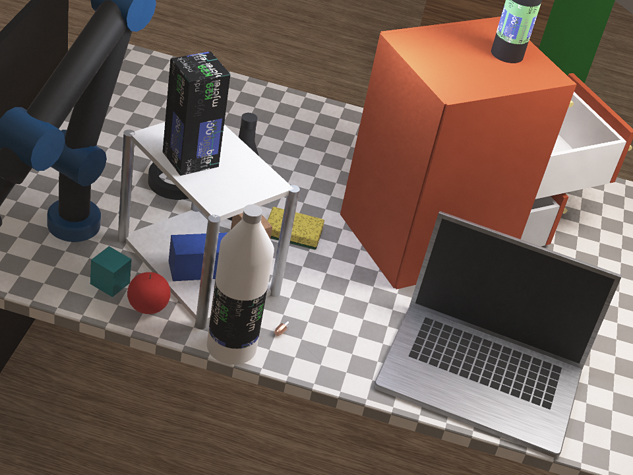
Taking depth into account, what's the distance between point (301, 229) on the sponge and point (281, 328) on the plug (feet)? 0.9 ft
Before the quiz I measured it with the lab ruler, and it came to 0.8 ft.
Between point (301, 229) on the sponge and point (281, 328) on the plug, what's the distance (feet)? 0.8 ft
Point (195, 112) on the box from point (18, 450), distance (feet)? 3.8 ft
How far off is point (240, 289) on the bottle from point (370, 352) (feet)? 0.9 ft
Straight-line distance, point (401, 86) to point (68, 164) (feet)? 1.8 ft
